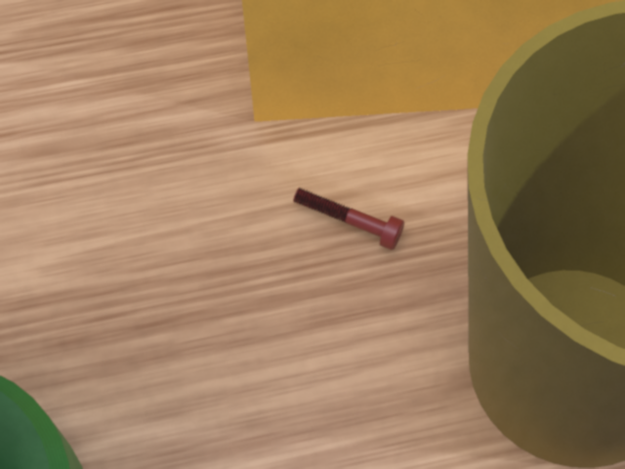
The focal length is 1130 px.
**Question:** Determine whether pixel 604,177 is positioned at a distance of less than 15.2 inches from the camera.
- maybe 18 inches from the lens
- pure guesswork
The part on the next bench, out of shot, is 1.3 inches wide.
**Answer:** yes

